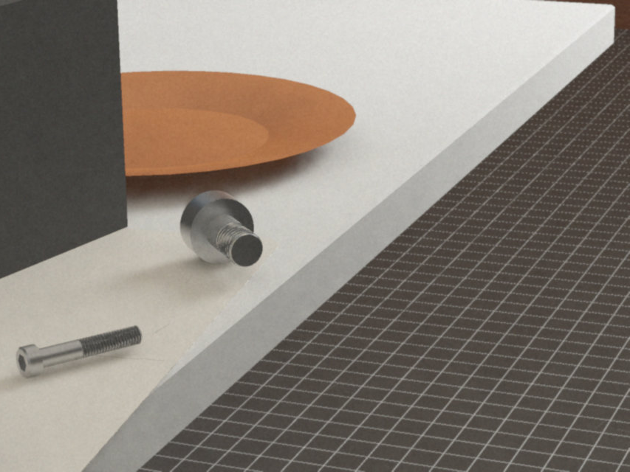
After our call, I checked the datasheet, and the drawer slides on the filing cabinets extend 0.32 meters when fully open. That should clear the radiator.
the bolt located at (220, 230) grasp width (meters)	0.03
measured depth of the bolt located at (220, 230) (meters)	0.85
